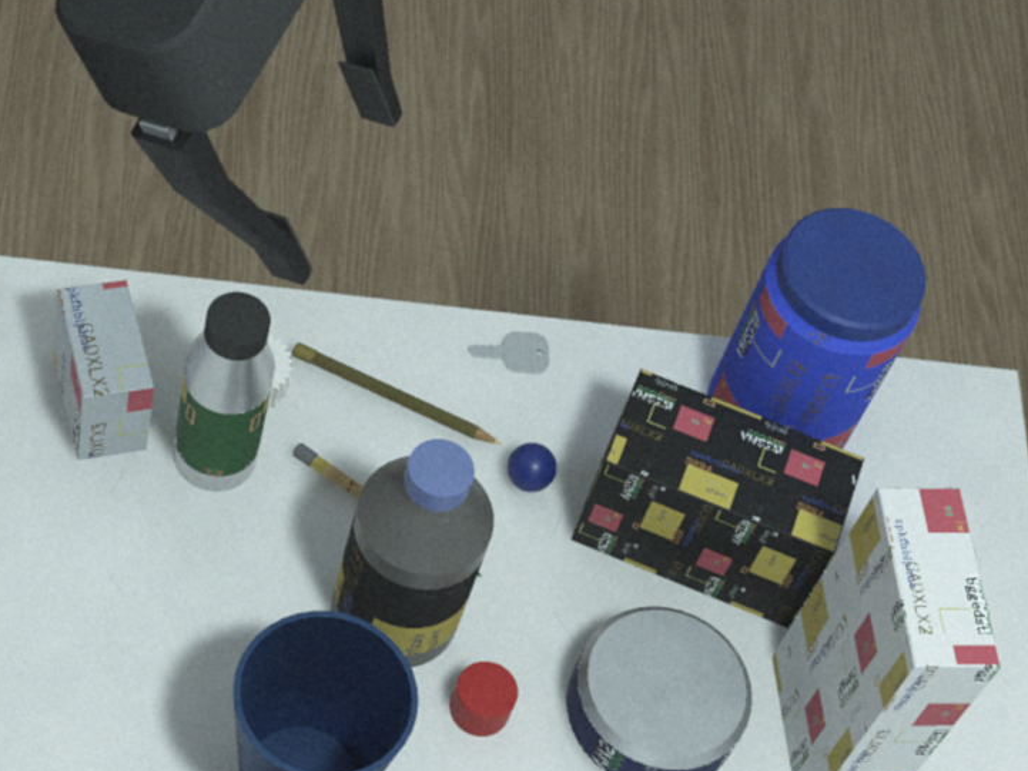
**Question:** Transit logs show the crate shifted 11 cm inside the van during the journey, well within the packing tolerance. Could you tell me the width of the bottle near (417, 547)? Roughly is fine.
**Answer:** Around 6 cm, I'd say.

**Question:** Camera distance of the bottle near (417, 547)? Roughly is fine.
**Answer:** About 110 cm from the camera.

